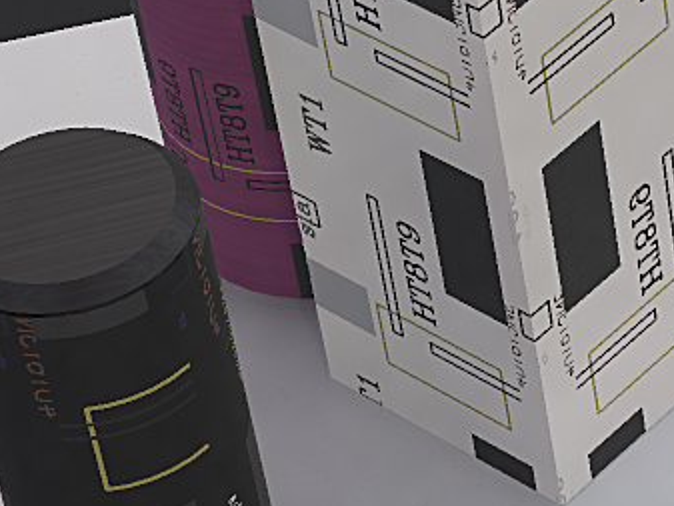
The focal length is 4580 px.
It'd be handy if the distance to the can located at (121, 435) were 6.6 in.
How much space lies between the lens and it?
35.1 in.
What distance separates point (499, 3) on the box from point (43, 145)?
3.7 in.
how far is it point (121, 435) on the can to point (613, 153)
5.1 in.
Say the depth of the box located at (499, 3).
35.5 in.
